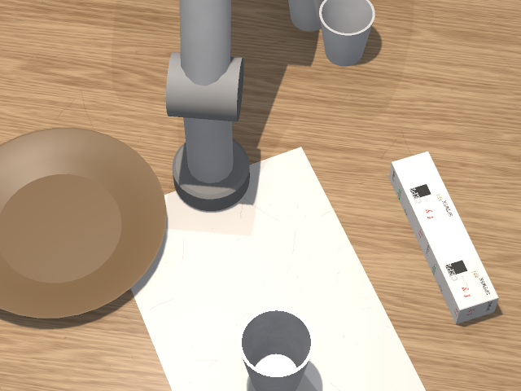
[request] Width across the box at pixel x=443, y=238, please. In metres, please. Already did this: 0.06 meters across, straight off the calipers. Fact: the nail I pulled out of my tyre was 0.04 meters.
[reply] 0.06 meters
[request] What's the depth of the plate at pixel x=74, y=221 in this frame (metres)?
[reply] ~1.71 meters
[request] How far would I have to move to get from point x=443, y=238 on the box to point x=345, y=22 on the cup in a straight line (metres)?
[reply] ~0.37 meters
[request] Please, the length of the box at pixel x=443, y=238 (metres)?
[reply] ~0.23 meters
